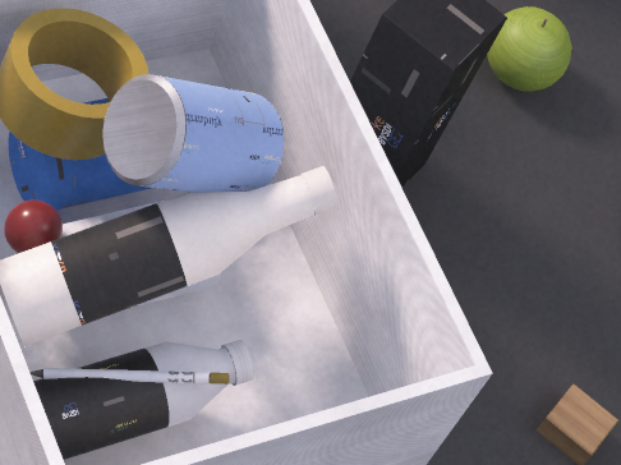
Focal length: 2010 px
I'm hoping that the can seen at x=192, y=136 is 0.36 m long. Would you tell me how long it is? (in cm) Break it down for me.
Distance from the camera ≈ 135.9 cm
Opposite edges: (103, 123), (282, 153)
Apparent size = √((282 − 103)² + (153 − 123)²) = 181 px
Actual size = distance from the camera × apparent size ÷ focal length = 135.9 × 181 ÷ 2010 = 12.2 cm
